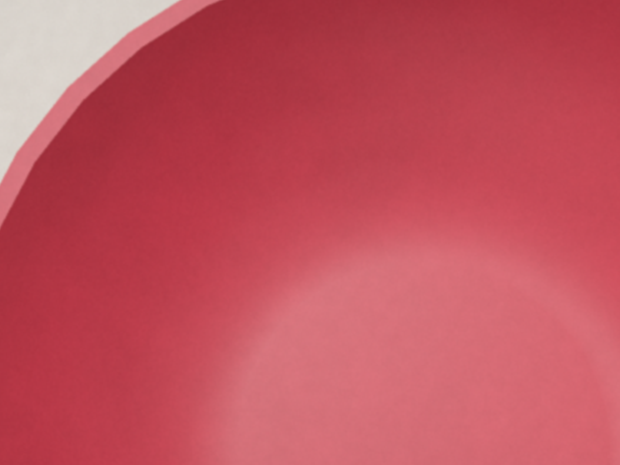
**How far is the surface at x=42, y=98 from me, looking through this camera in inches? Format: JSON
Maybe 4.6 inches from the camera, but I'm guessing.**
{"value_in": 13.6}

